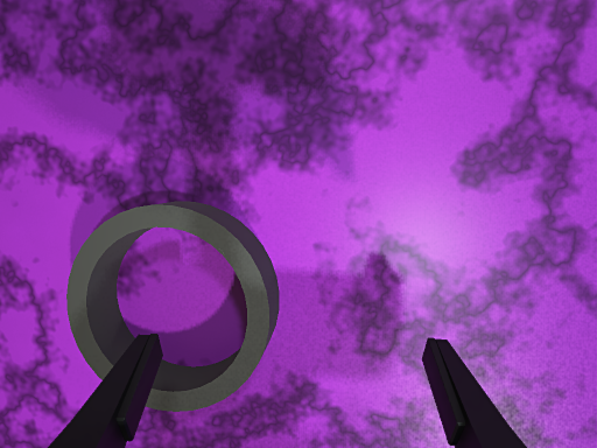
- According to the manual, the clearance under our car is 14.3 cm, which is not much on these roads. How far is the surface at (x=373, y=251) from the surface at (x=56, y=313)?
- About 17 cm apart.
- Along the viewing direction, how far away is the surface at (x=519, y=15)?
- The camera is 16.6 cm from the surface at (x=519, y=15).
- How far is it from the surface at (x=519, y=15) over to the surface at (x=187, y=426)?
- Roughly 25 cm in a straight line.
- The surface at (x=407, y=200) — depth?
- 18.1 cm, roughly.
